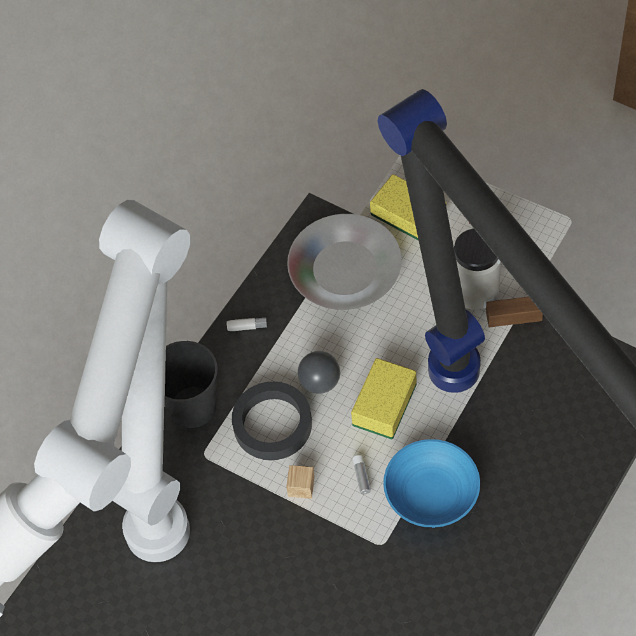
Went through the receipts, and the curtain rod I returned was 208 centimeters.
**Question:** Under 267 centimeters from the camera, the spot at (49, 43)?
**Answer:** nope

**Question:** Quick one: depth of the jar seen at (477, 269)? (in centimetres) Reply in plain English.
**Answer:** Its depth is about 208 centimeters.

